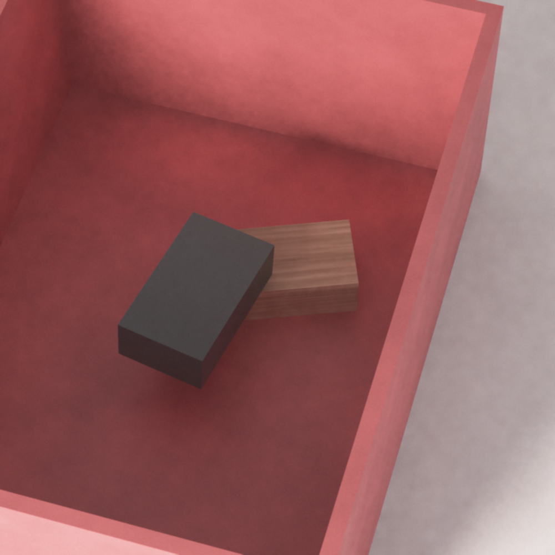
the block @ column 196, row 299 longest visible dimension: 0.103 m
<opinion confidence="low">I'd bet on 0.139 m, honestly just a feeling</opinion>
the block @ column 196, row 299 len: 0.103 m
